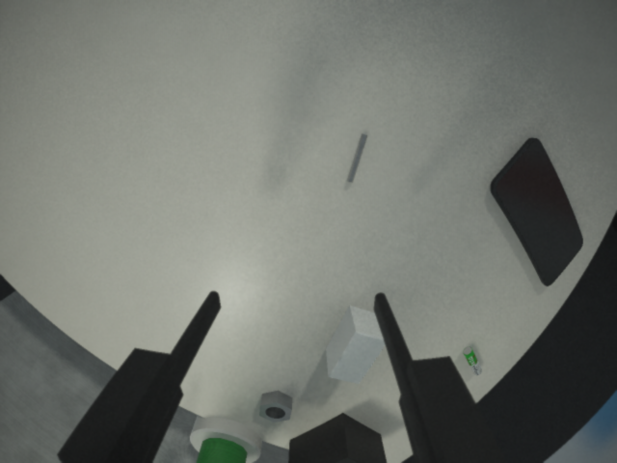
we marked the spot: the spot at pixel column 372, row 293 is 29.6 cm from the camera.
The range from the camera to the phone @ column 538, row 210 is 25.8 cm.
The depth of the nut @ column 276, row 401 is 32 cm.
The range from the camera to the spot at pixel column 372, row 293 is 29.6 cm.
